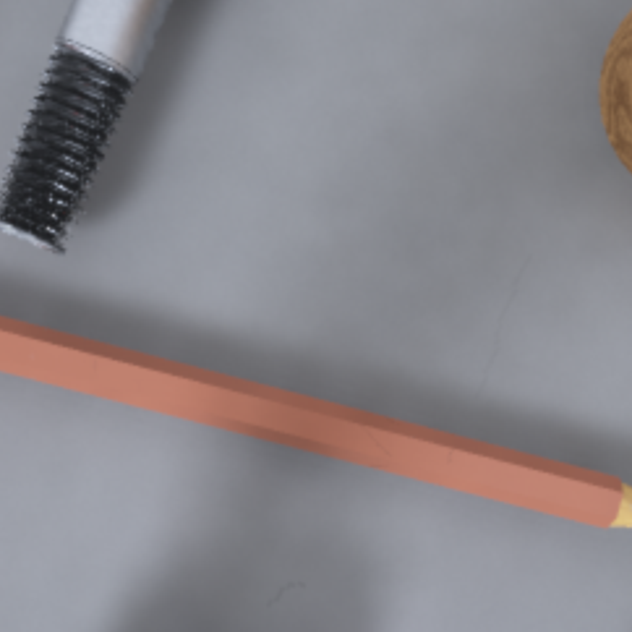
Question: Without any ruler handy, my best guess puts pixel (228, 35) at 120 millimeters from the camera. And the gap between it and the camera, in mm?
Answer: 146 mm

